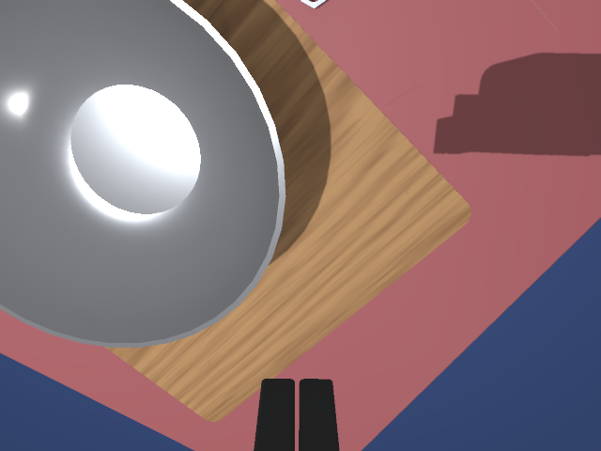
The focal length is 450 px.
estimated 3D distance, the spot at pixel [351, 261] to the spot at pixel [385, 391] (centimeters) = 11
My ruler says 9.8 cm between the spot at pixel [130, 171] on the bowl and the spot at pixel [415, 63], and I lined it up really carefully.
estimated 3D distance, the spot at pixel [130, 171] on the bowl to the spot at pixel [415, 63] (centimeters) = 9.8
